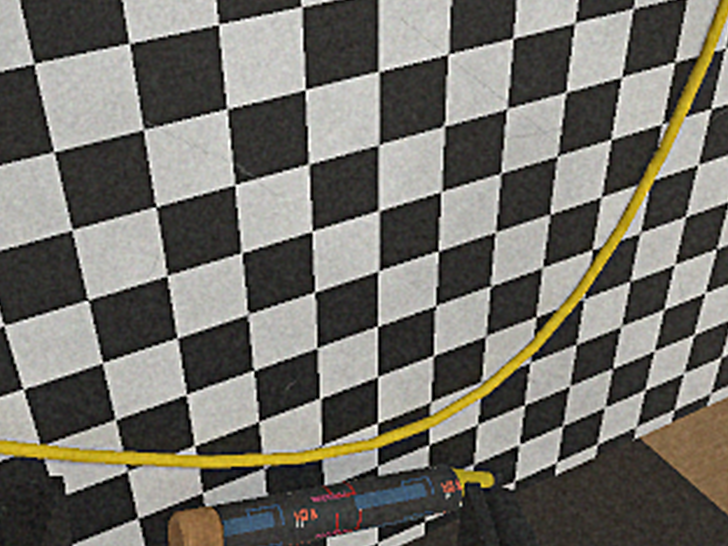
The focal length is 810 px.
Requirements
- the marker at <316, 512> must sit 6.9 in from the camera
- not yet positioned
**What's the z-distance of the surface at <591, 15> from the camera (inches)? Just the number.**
8.3

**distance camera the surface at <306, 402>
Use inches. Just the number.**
9.2

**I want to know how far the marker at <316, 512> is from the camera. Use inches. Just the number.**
9.5

